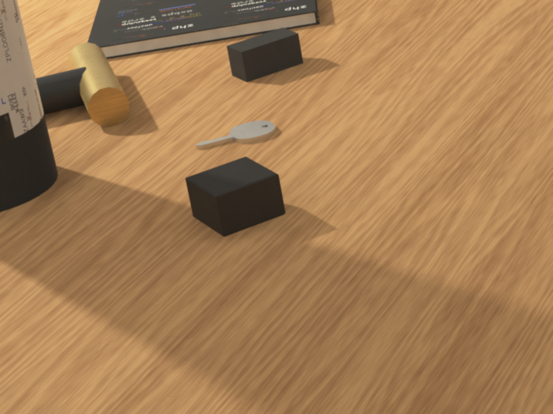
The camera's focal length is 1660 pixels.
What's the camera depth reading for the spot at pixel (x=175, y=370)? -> About 75.1 centimetres
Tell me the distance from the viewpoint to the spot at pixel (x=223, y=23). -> About 120 centimetres
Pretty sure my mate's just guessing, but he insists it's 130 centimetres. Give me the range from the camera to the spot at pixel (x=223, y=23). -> About 120 centimetres
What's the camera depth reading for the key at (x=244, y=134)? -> About 100.5 centimetres
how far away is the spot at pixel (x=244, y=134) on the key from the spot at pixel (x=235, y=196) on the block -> About 13.7 centimetres
